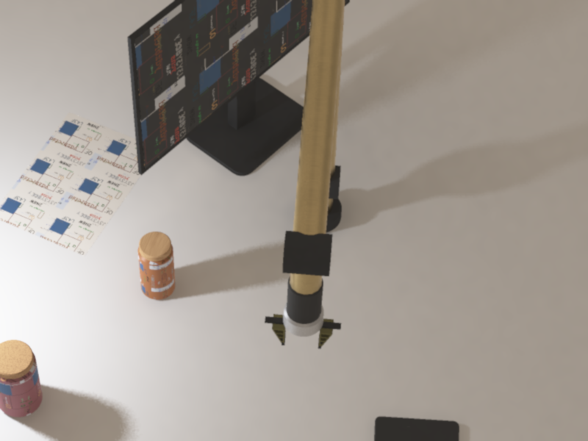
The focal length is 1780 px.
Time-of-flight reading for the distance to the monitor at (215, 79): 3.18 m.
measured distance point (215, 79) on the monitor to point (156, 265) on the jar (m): 0.36
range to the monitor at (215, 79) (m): 3.18
